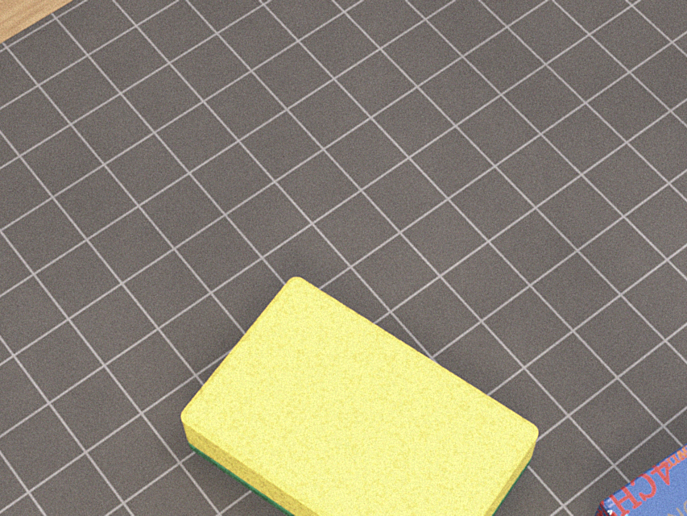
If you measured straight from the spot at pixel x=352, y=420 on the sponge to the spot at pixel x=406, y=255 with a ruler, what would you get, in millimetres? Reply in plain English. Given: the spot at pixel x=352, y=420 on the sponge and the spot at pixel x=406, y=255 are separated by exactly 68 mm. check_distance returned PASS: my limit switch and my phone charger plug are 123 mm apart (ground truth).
It comes to 68 mm.

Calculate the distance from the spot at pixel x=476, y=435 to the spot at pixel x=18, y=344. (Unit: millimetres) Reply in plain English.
Straight line: 137 mm.

